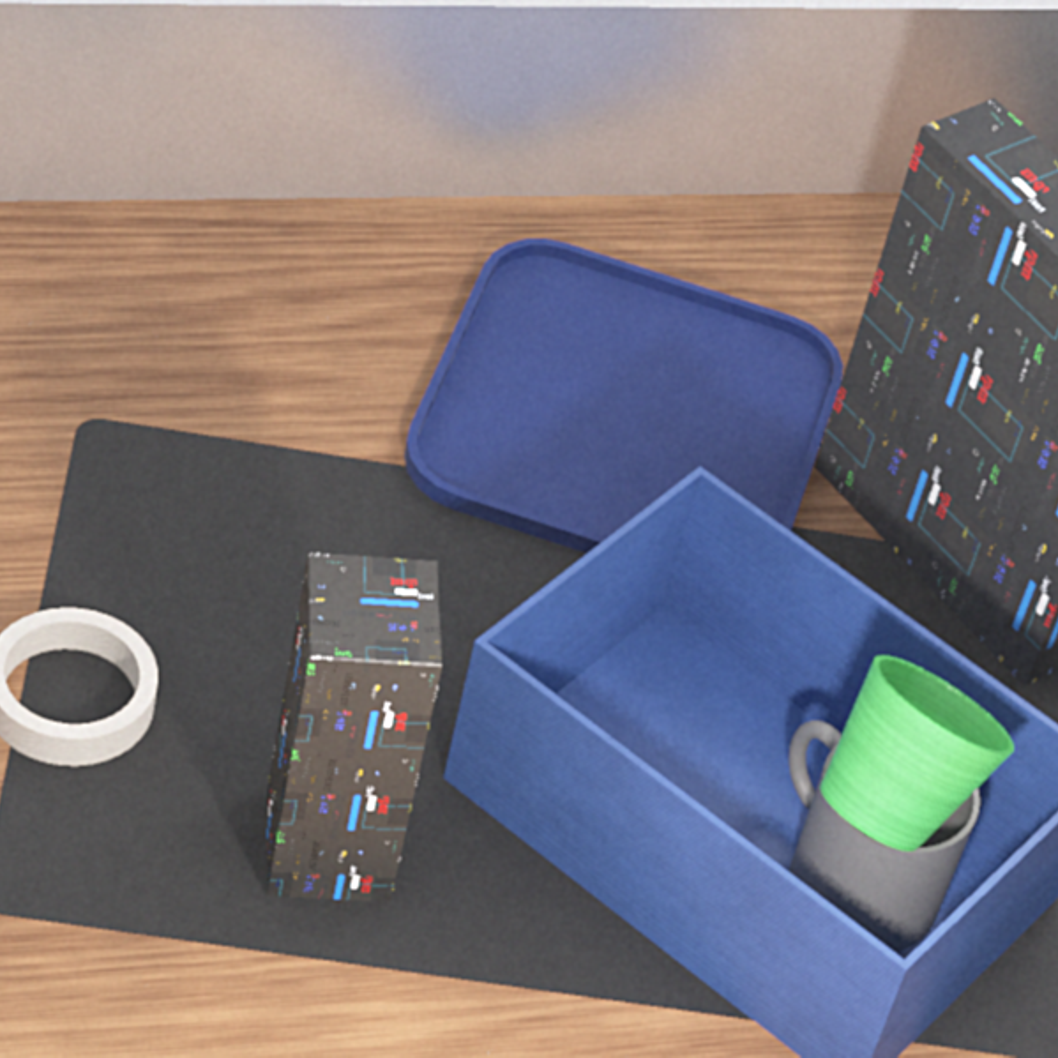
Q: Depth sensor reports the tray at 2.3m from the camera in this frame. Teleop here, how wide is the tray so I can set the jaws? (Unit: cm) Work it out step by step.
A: Distance = 230.0 cm (your figure)
Opposite edges: (444, 355), (810, 473)
Size in pixels = √((810 − 444)² + (473 − 355)²) = 385 px
Focal length ≈ 3670 px
Real size = distance × size in pixels ÷ focal length = 230.0 × 385 ÷ 3670 = 24.1 cm
